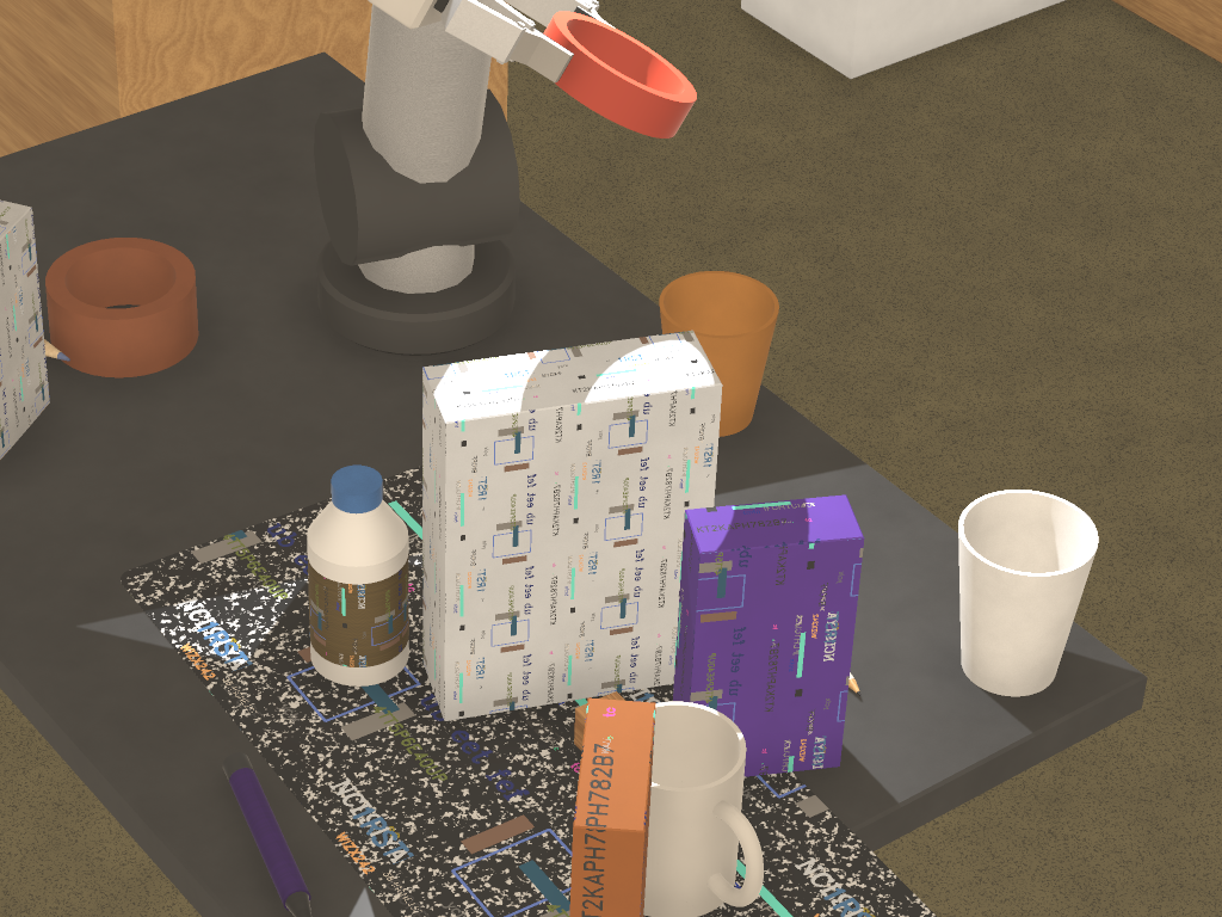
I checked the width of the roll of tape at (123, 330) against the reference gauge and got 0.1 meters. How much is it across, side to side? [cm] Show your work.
Actual size = 10.0 cm, as given
There's nothing to calculate: the width is 10.0 cm.
